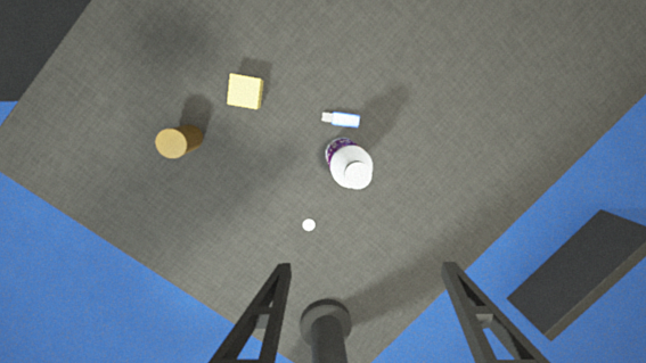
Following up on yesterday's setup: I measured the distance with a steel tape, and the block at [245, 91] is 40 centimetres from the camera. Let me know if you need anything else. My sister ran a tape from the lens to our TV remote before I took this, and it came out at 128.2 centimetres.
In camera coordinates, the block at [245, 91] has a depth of 40 centimetres.
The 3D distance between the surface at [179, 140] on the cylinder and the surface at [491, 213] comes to 46 centimetres.
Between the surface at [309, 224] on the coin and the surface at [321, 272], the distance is 8.4 centimetres.
